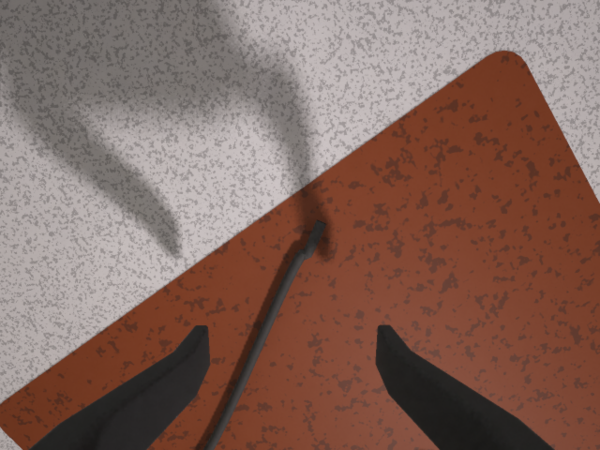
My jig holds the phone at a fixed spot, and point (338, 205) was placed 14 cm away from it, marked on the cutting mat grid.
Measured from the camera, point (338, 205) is 14 cm away.
